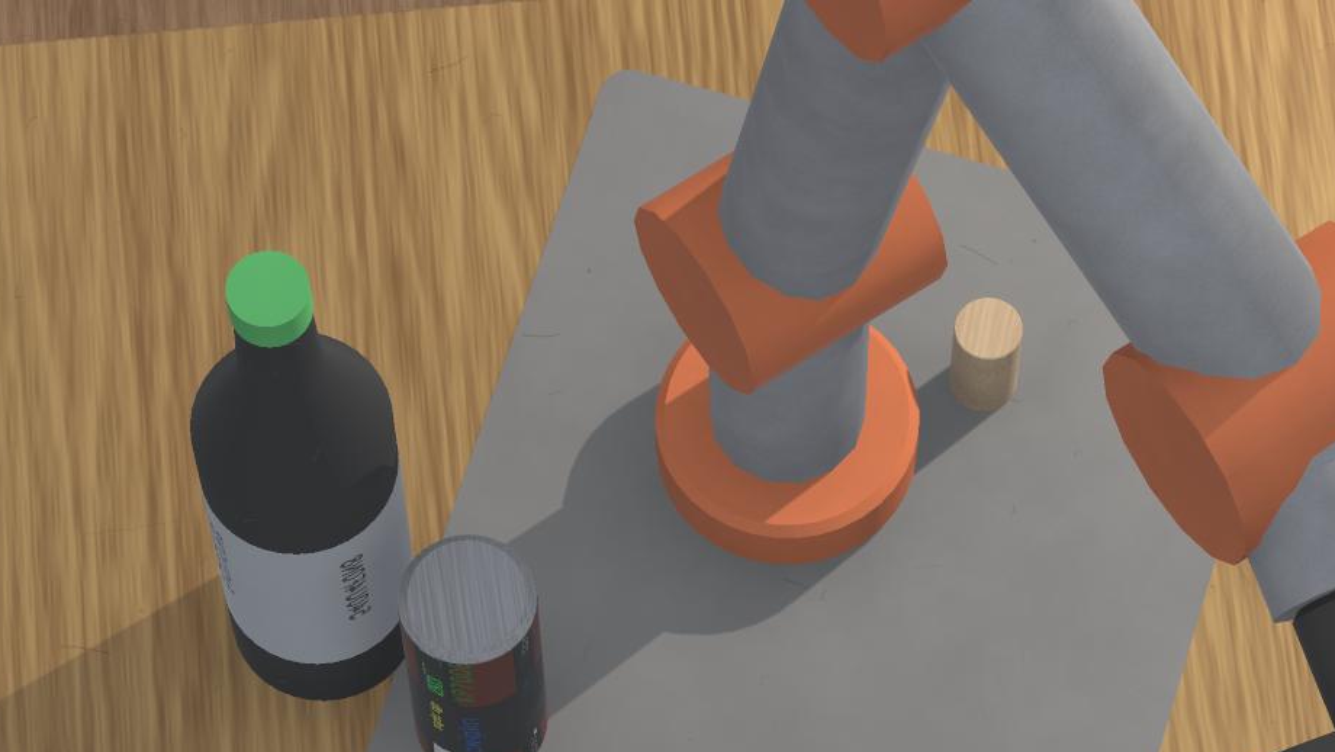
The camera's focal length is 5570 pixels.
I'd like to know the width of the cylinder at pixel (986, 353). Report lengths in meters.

Probably around 0.03 metres.

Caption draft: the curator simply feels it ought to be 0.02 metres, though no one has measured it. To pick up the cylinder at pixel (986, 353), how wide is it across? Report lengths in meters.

0.03 metres

